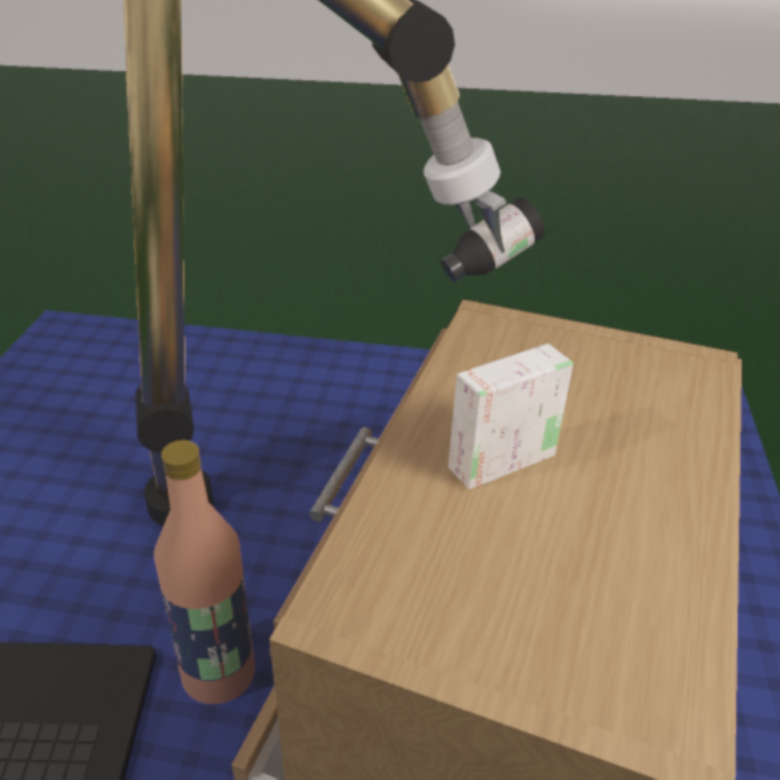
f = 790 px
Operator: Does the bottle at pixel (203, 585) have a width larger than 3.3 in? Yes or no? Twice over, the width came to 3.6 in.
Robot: yes
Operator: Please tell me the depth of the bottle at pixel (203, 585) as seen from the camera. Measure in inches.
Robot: 34.5
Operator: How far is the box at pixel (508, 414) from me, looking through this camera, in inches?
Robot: 26.9
